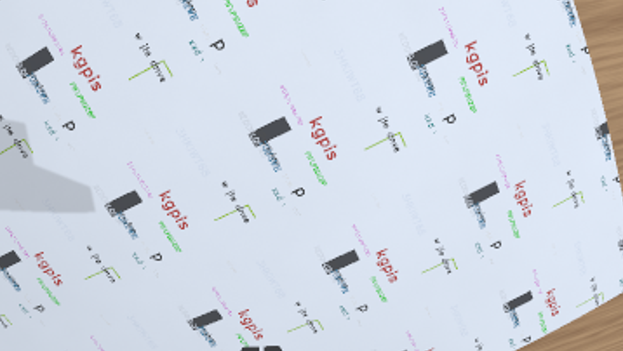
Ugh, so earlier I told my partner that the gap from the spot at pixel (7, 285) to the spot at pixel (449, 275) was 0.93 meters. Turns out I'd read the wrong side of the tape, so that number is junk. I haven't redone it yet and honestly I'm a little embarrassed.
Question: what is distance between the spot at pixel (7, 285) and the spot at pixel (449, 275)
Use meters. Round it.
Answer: 0.16 meters

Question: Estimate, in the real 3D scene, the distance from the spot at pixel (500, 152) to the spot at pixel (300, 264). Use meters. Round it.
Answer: 0.08 meters

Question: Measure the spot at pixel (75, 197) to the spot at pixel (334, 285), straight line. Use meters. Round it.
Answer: 0.09 meters

